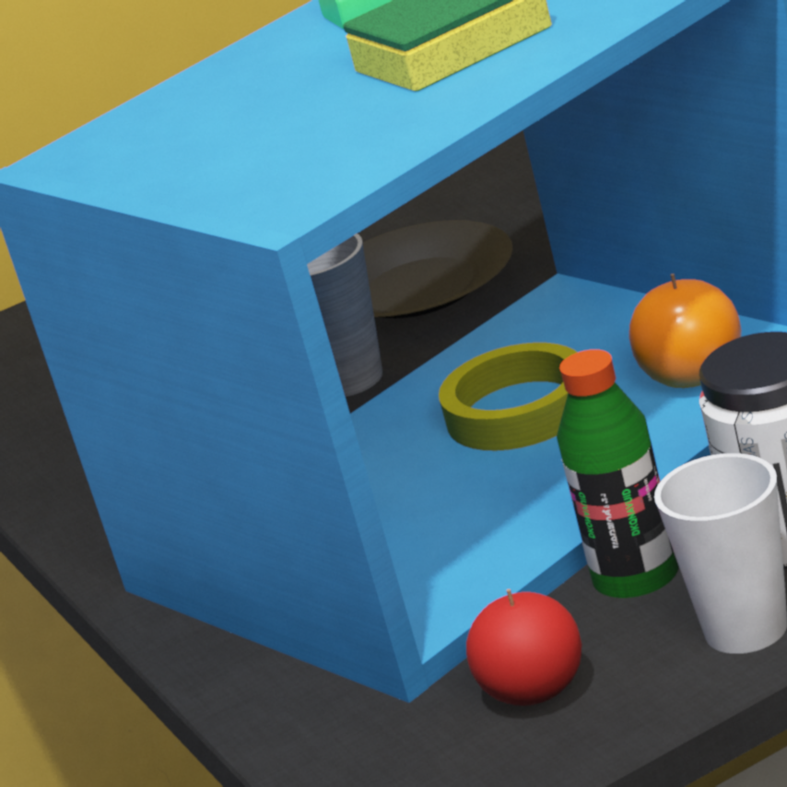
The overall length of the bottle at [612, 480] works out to 0.15 meters.
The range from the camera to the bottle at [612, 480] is 1.57 meters.
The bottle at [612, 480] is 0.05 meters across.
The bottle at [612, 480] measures 0.05 meters across.
